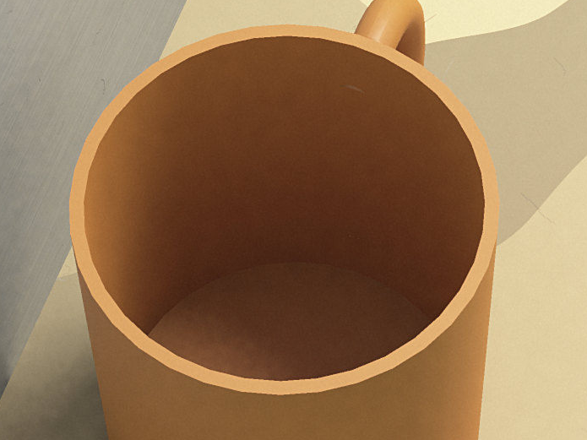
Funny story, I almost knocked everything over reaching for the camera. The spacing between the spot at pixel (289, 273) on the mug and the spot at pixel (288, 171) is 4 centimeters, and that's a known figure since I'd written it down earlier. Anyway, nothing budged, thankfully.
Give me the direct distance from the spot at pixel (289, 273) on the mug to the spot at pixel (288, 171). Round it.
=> It's 4 centimeters.
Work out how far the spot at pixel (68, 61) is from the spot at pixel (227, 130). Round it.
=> Straight line: 4 centimeters.
